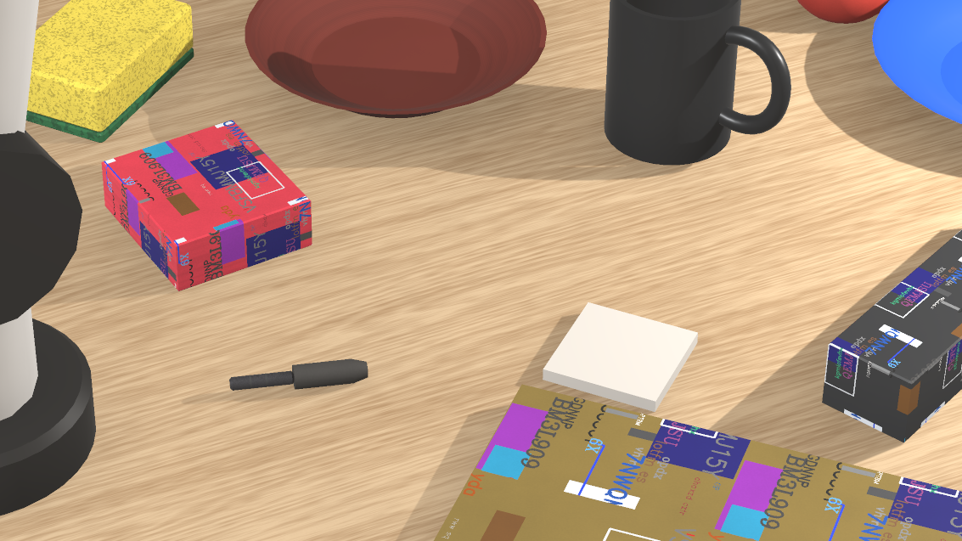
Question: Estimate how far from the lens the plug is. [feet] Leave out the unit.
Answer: 4.3

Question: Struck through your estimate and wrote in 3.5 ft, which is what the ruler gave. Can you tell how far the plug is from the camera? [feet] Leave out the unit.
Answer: 3.5

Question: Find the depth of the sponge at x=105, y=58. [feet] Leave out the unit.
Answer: 4

